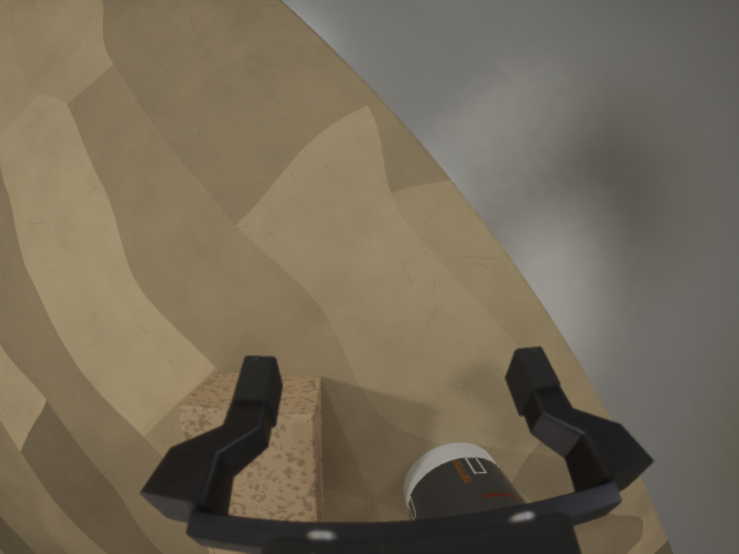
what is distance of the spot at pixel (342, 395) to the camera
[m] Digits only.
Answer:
0.158
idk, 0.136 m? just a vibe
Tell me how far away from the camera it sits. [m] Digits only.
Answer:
0.158
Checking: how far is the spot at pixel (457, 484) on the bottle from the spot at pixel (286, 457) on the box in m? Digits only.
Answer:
0.07
